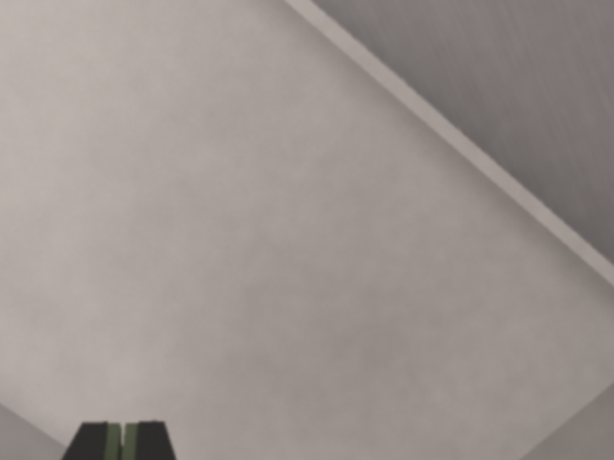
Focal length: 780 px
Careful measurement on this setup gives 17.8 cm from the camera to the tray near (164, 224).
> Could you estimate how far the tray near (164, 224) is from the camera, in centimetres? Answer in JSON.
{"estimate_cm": 17.8}
